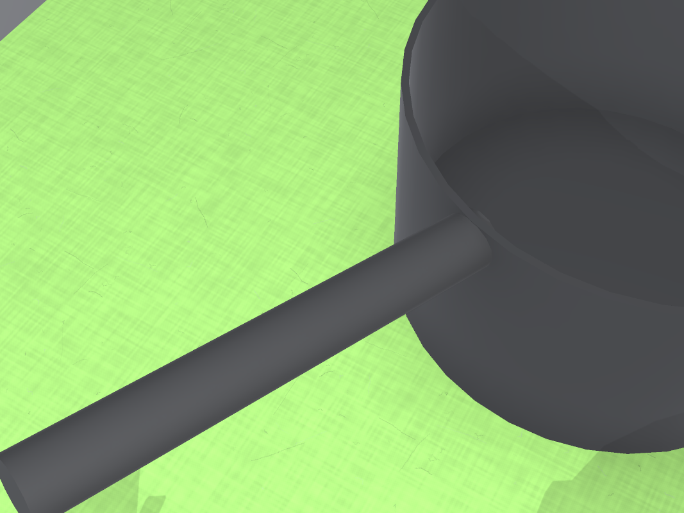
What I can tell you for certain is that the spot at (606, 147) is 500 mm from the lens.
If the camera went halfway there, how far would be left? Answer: 250 mm
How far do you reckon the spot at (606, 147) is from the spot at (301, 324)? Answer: approx. 264 mm
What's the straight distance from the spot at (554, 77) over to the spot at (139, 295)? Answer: approx. 232 mm
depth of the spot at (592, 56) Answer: approx. 486 mm
